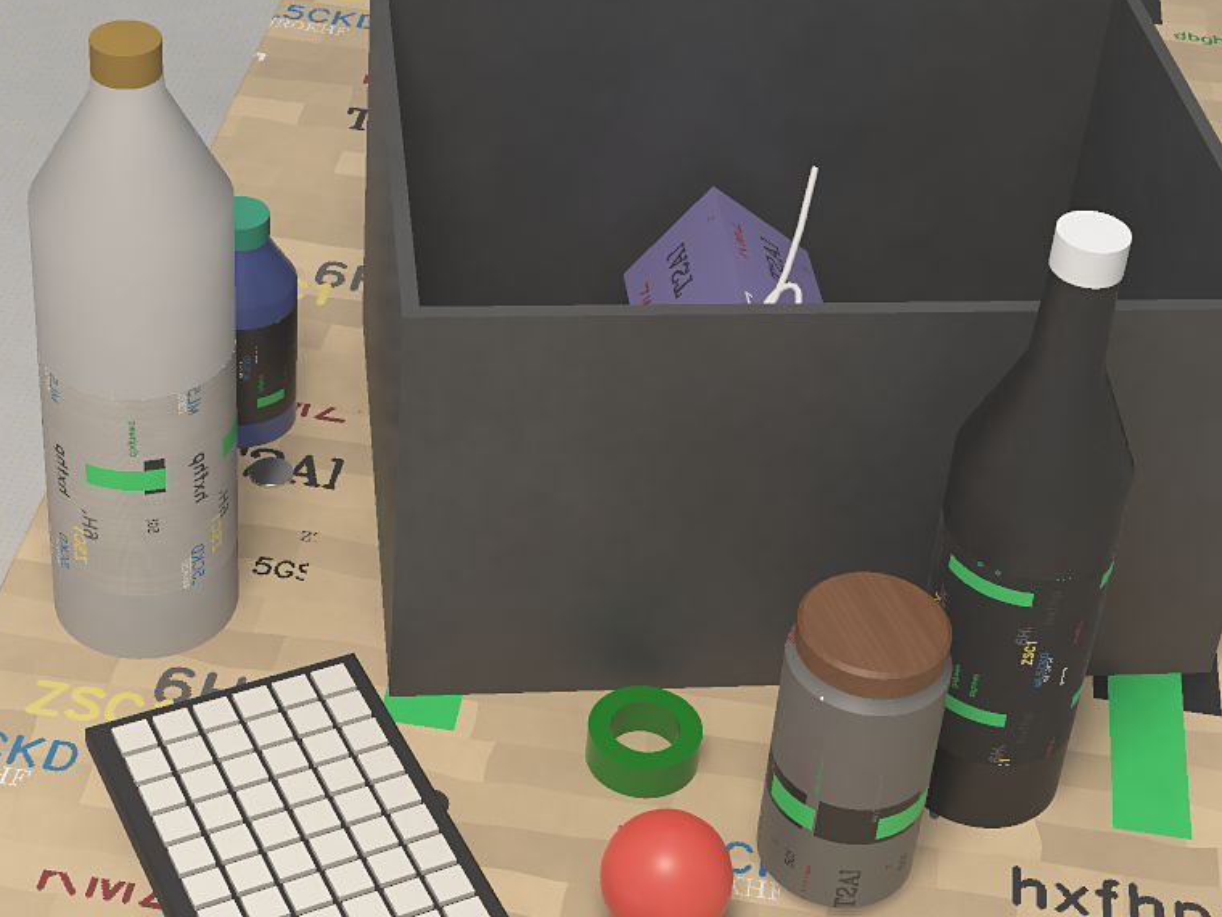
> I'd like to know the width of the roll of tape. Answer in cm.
Maybe 5.1 cm.
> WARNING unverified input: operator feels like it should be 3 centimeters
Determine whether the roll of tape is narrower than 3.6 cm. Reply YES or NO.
NO
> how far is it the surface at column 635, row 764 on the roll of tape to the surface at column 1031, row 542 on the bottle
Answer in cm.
My estimate is 21.4 cm.
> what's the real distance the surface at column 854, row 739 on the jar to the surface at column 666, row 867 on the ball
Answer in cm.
It comes to 9.5 cm.
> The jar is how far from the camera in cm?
About 107.6 cm.
